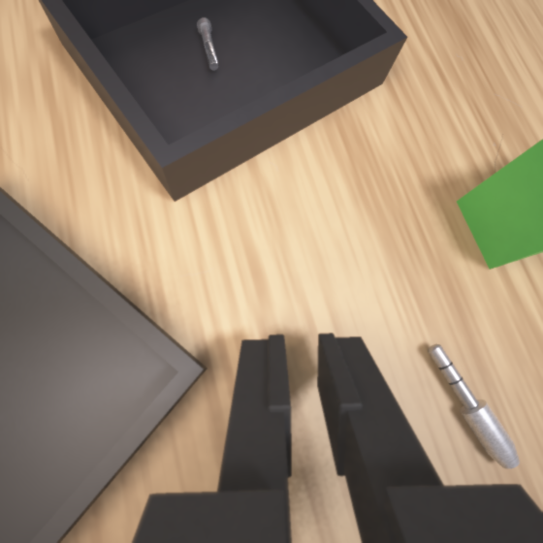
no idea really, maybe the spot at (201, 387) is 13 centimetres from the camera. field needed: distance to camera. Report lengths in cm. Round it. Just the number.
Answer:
14
